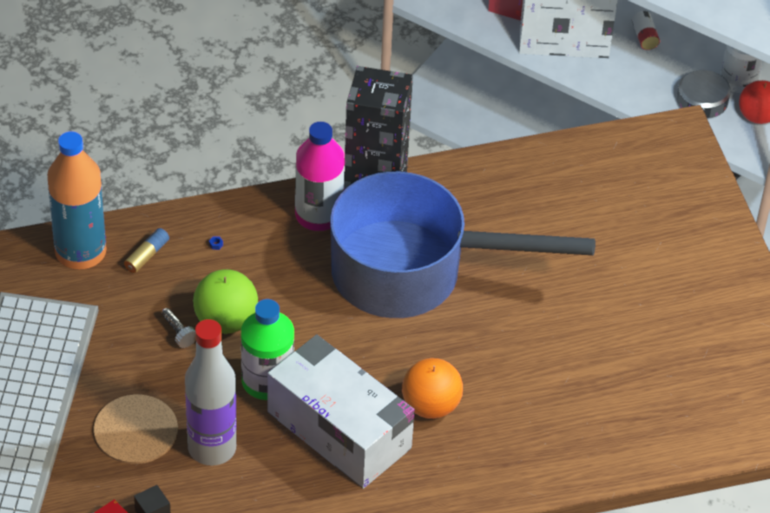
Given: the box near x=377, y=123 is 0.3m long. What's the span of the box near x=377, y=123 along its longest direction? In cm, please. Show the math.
True size = 30.0 cm (from the question)
Answer: 30.0 cm
